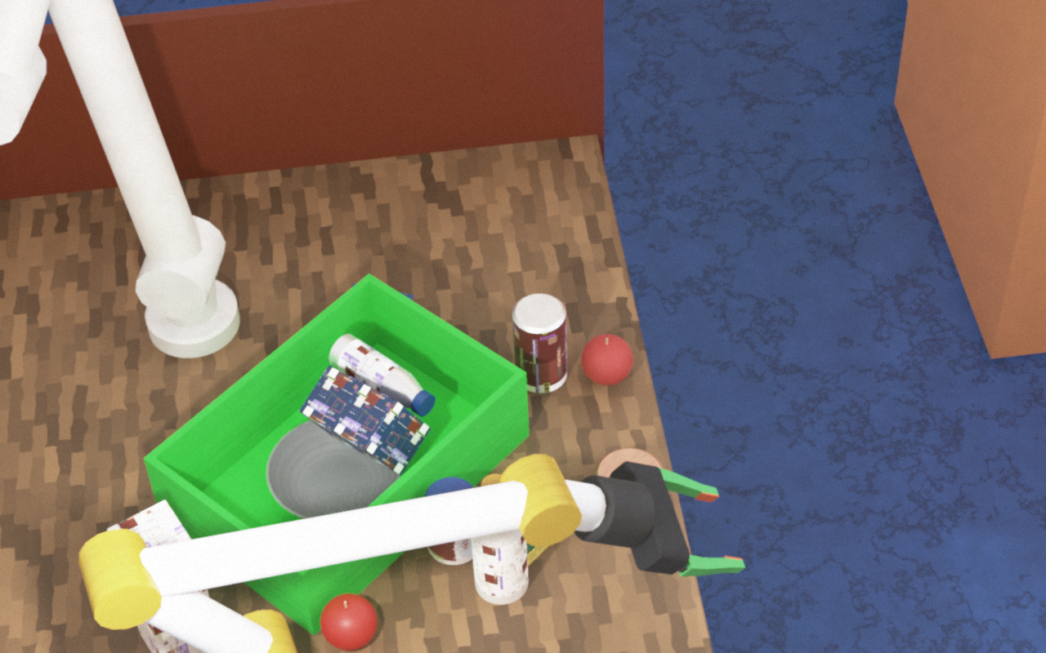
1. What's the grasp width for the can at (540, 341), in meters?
0.06 metres
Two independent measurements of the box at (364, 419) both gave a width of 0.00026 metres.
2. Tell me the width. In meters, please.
That 0.00026 metres doesn't fit this picture. I'd estimate 0.07 metres.
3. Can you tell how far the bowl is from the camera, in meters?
2.44 metres
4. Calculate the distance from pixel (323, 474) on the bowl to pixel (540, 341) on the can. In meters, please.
0.31 metres
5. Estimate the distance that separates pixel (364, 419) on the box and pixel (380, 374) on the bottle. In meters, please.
0.08 metres
